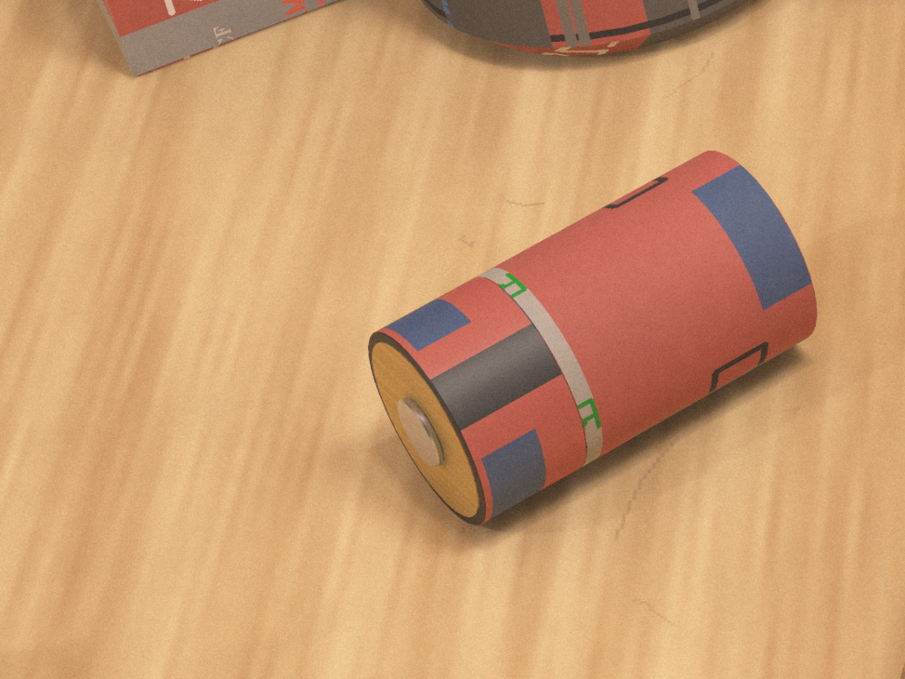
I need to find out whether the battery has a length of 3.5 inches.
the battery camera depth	22.2 inches
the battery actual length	2.7 inches
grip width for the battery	1.3 inches
